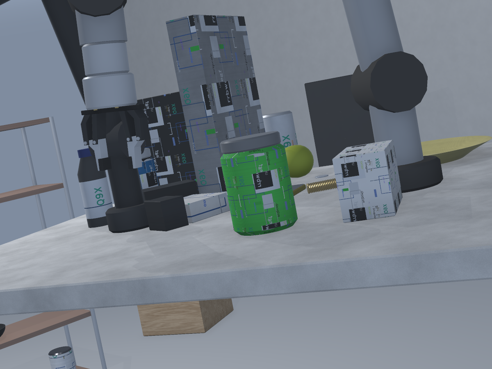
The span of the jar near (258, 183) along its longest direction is 11.9 cm.
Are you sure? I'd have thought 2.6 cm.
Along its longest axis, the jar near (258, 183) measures 11.9 cm.
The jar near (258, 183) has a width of 7.9 cm.
